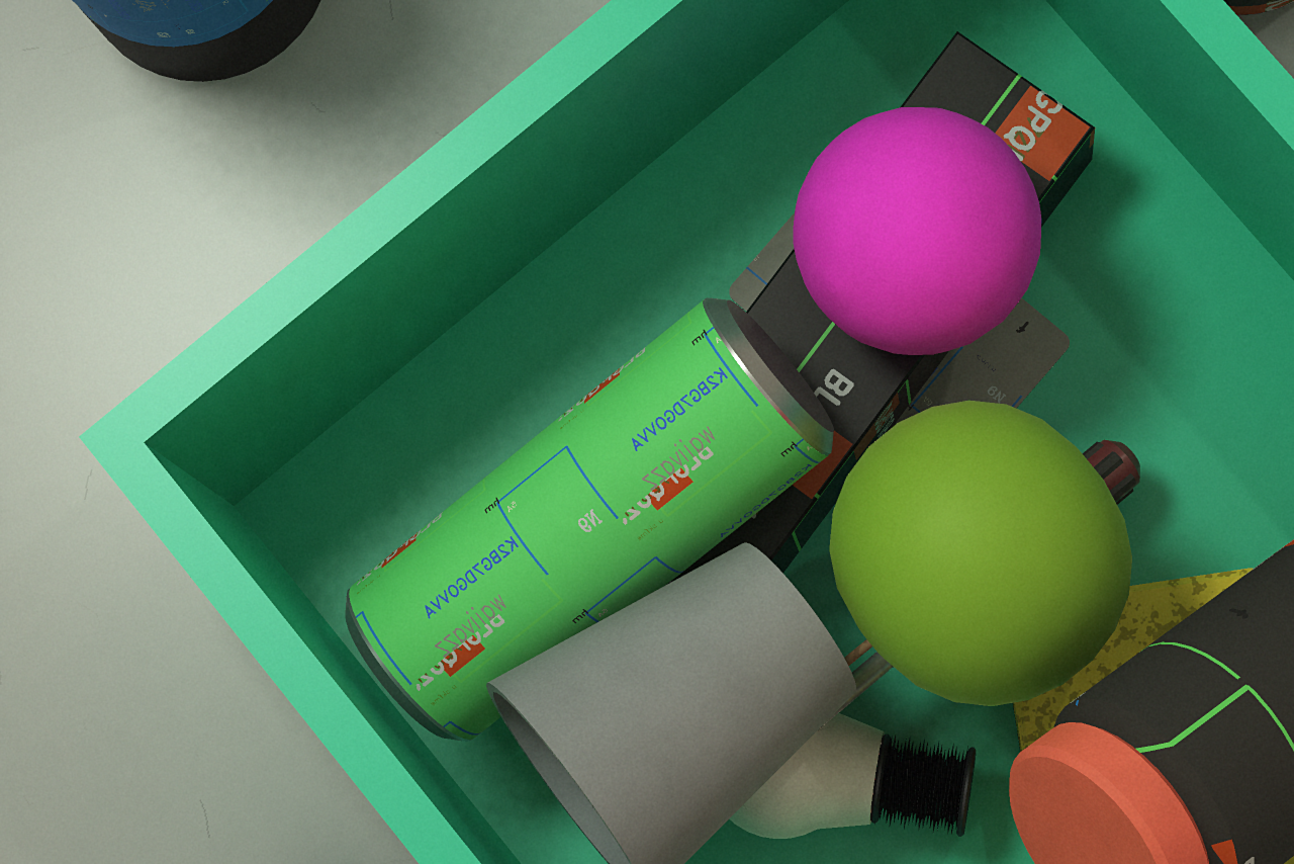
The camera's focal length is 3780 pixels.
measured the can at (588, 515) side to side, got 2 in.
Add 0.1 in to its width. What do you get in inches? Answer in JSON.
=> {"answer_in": 2.1}
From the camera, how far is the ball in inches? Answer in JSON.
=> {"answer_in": 38.4}
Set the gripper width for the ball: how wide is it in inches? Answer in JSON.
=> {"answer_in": 2.6}
